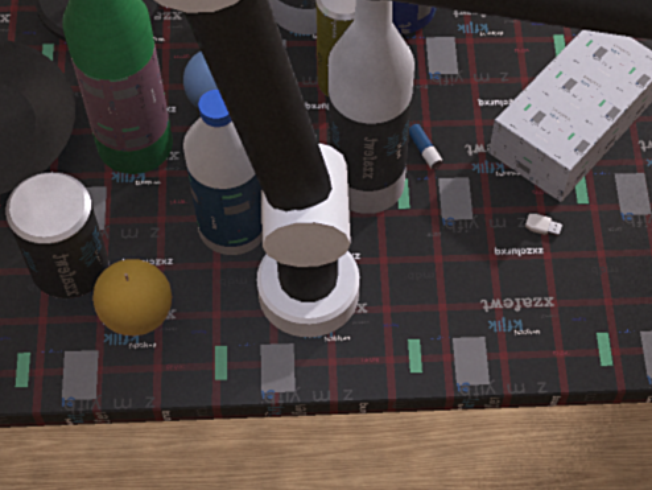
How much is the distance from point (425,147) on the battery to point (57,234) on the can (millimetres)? 385 millimeters
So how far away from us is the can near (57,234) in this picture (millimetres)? 1149 millimeters
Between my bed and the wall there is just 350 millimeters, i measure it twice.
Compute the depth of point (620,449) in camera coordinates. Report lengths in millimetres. 2063 millimeters
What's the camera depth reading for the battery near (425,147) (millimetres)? 1313 millimeters
